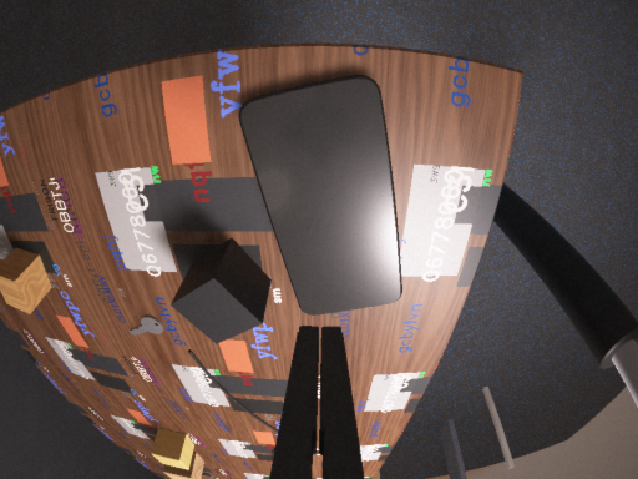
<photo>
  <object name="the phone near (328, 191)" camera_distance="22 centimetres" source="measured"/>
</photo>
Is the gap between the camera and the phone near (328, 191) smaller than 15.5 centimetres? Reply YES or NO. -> NO
